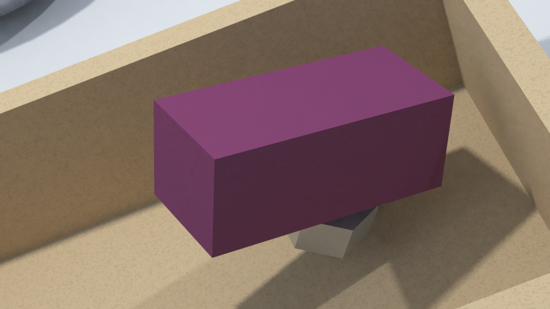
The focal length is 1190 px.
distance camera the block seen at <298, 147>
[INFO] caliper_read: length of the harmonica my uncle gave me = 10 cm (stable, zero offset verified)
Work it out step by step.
Actual size ≈ 10.9 cm
Edges: (154, 185), (451, 115)
Size in the image = √((451 - 154)² + (185 - 115)²) = 305 px
Distance from the camera = focal length · actual size / size in the image = 1190 · 10.9 / 305 = 42.5 cm
